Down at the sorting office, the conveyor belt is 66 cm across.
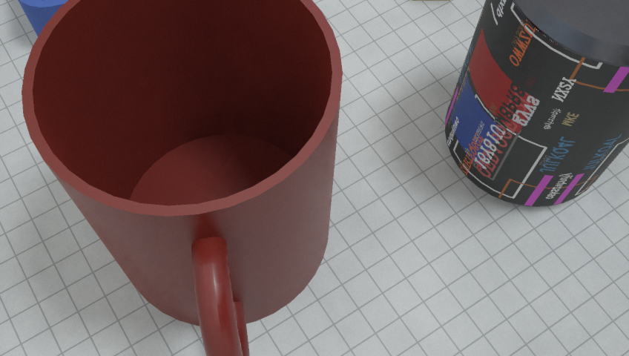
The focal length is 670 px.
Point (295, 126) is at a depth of 27.6 cm.
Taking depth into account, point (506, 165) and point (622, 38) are 8 cm apart.
